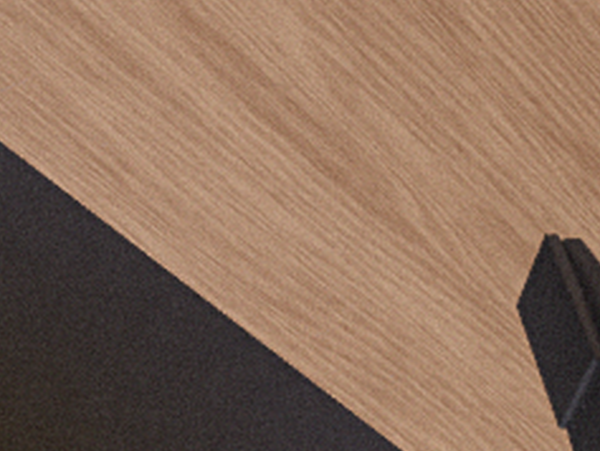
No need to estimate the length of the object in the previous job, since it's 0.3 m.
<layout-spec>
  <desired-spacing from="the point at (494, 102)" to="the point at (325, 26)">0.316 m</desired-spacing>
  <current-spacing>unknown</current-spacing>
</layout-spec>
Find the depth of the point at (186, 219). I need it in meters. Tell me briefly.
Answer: Approximately 0.507 m.
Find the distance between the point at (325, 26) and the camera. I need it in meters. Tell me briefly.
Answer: The depth is 0.446 m.
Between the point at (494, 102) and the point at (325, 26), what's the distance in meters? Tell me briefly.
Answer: The distance is about 0.085 m.
